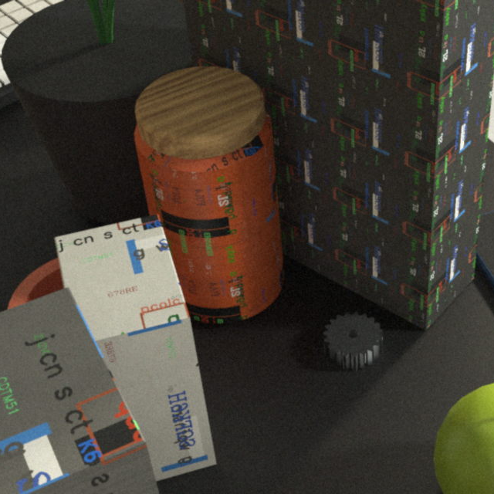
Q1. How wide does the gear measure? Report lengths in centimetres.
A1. 3.6 cm

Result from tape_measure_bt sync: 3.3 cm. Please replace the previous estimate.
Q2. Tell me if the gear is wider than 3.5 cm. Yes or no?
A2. No

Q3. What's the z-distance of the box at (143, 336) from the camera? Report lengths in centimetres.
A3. 44.8 cm

